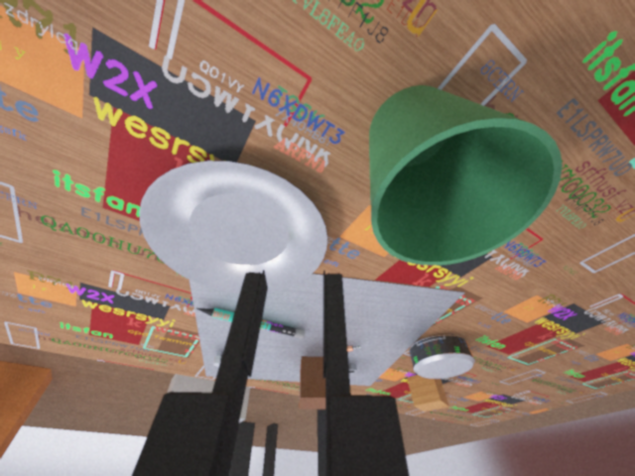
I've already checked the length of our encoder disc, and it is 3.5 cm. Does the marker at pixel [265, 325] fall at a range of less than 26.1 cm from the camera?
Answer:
No
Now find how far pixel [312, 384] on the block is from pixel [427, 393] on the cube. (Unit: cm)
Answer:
About 22.2 cm
